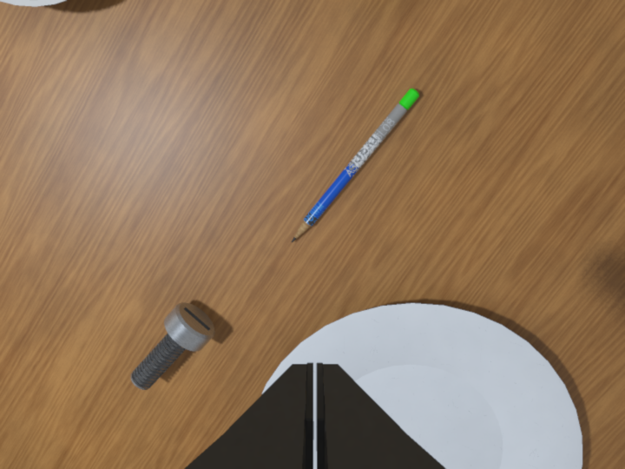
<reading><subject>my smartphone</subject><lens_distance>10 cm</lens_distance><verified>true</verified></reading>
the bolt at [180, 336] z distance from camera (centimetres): 30
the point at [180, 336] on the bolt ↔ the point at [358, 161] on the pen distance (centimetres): 15
